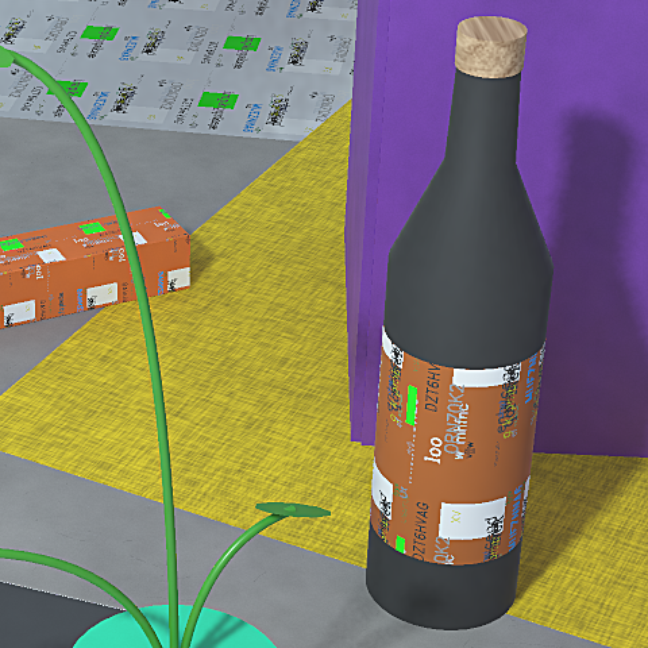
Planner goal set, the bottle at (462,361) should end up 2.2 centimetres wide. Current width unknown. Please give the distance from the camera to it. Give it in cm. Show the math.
Real size ≈ 7.5 cm
Opposite edges: (383, 317), (546, 329)
Apparent size = √((546 - 383)² + (329 - 317)²) = 163 px
Focal length ≈ 2040 px
Distance = focal length × real size / apparent size = 2040 × 7.5 / 163 = 93.9 cm
